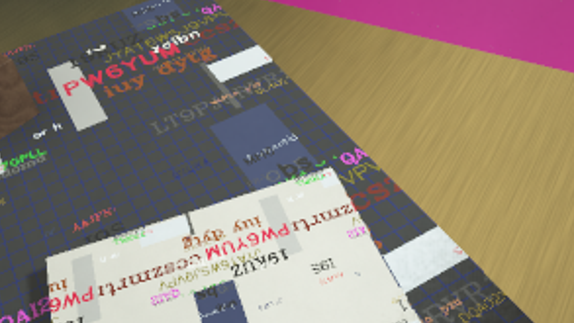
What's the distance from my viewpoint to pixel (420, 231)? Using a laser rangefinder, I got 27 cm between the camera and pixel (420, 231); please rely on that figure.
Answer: 27 cm
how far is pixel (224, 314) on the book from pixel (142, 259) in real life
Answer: 4.7 cm
